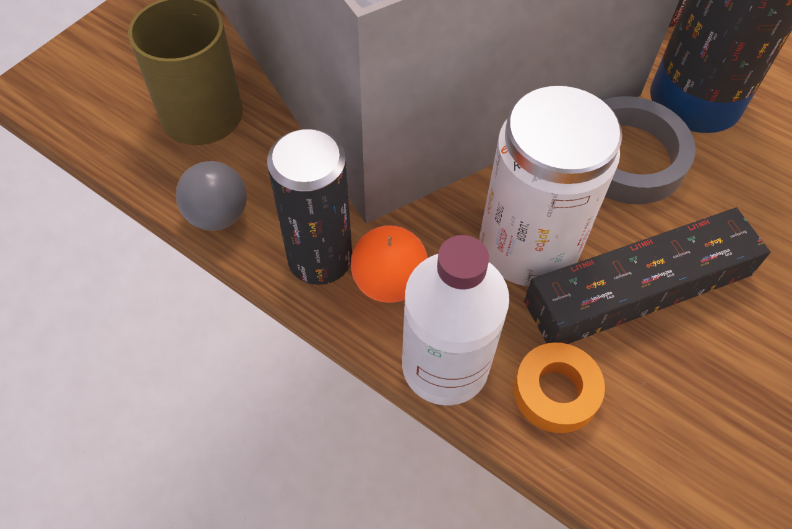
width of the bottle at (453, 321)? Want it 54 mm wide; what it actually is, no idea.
63 mm
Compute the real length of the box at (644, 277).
190 mm
